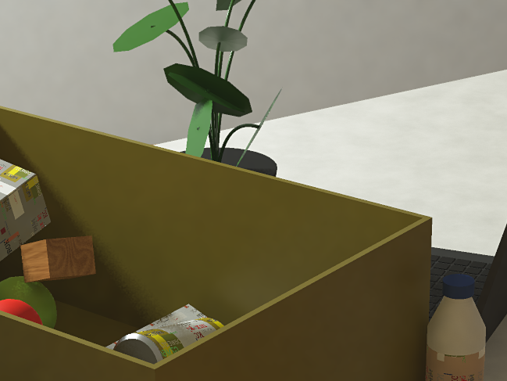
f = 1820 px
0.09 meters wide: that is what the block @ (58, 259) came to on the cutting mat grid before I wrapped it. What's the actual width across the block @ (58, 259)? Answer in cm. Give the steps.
Real size ~ 9.0 cm, as given
Answer: 9.0 cm
